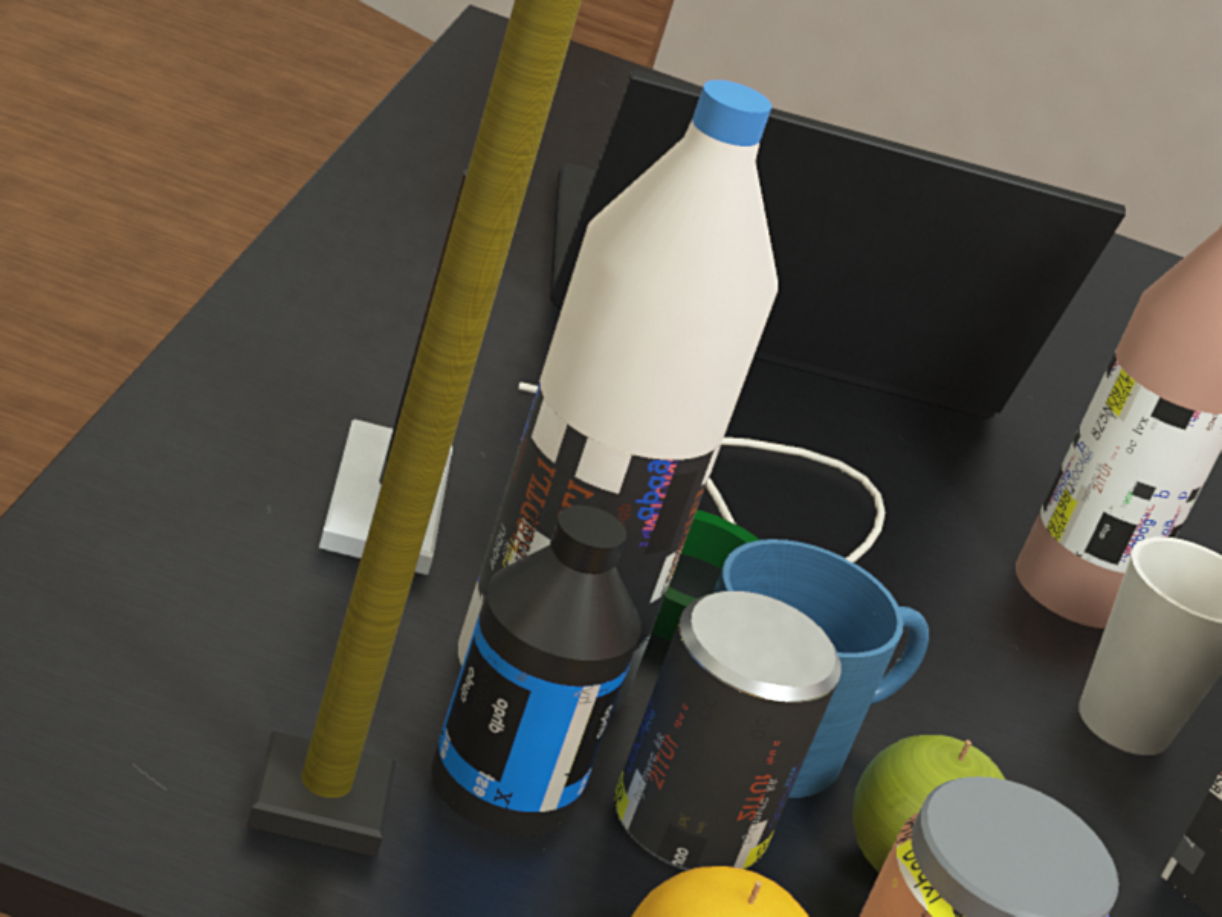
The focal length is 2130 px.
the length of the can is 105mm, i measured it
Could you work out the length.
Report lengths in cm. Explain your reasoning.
Real size: about 10.5 cm, as given
There's nothing to calculate: the length is 10.5 cm.
